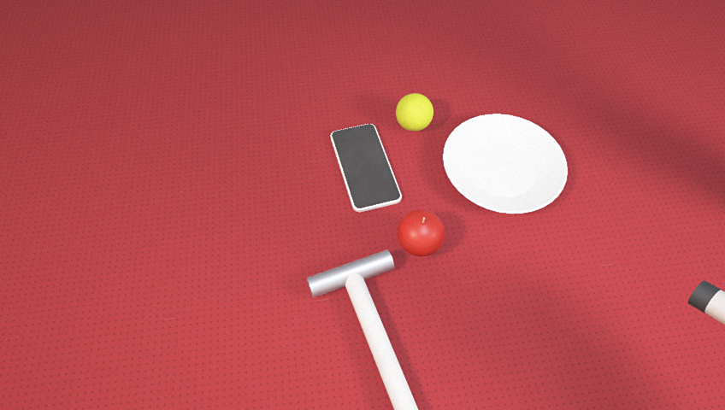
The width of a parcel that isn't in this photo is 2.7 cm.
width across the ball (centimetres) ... 5.4
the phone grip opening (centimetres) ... 7.1
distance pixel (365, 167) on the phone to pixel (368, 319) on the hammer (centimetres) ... 23.6
